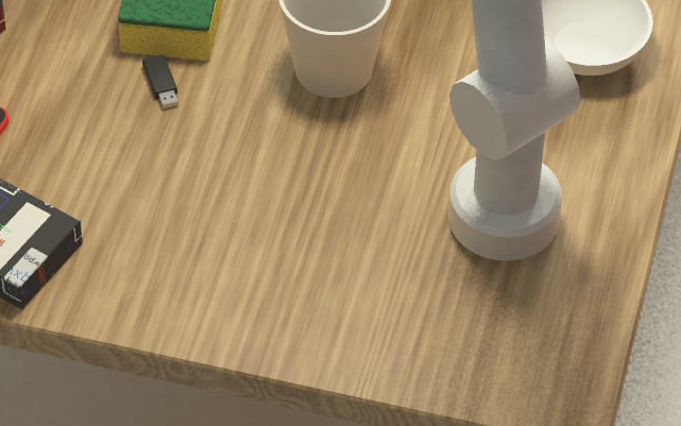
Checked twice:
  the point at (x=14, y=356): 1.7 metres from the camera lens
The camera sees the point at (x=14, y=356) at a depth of 1.7 metres.
